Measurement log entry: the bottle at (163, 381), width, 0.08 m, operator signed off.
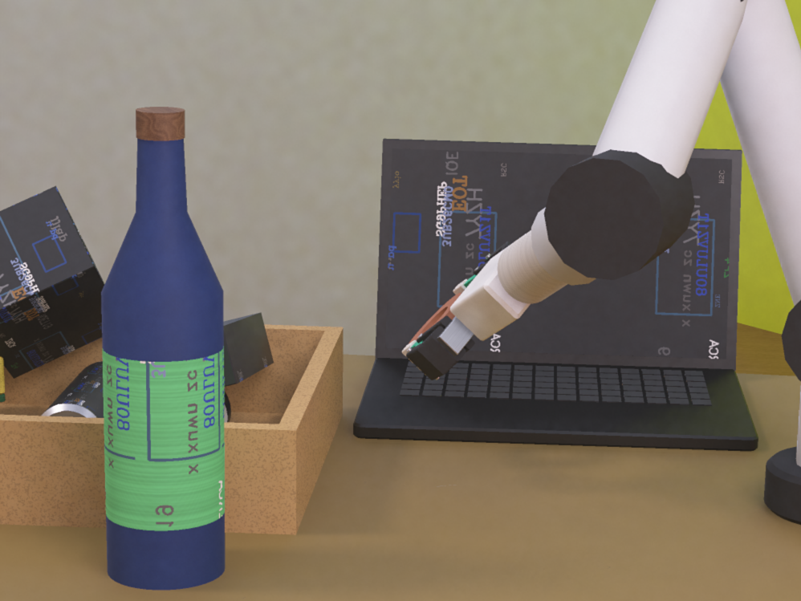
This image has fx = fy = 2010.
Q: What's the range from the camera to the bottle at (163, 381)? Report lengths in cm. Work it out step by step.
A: Actual size ≈ 8.0 cm (your figure)
Endpoints: (102, 349), (223, 348)
Size in the image = √((223 - 102)² + (349 - 348)²) = 121 px
Distance from the camera = focal length · actual size / size in the image = 2010 · 8.0 / 121 = 132.9 cm
